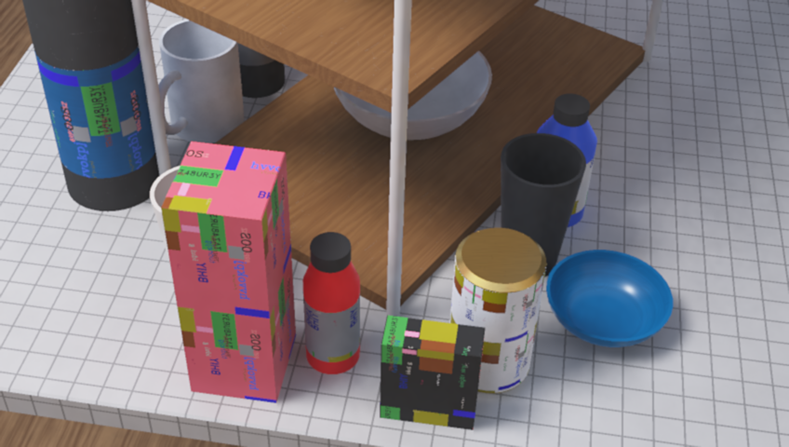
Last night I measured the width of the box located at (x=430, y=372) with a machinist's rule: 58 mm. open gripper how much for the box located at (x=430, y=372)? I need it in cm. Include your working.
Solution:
Real size ≈ 5.8 cm (from the question)
No estimate is needed, so the answer is 5.8 cm.
